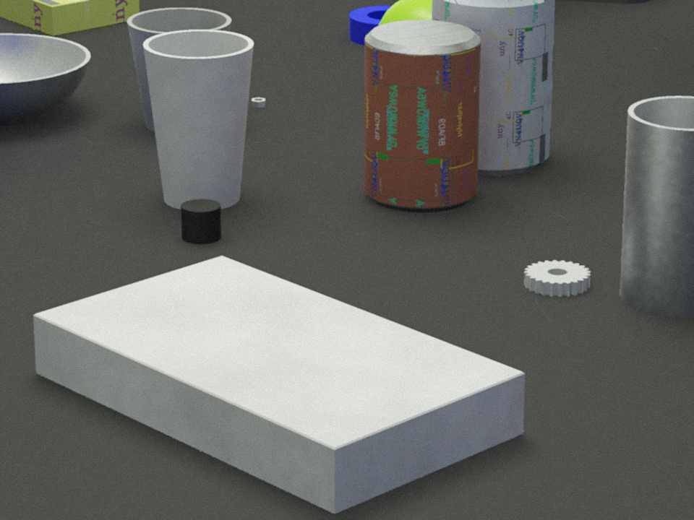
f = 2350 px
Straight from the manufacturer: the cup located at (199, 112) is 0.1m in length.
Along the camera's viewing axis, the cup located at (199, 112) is 1.31m out.
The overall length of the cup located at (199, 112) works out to 0.1m.
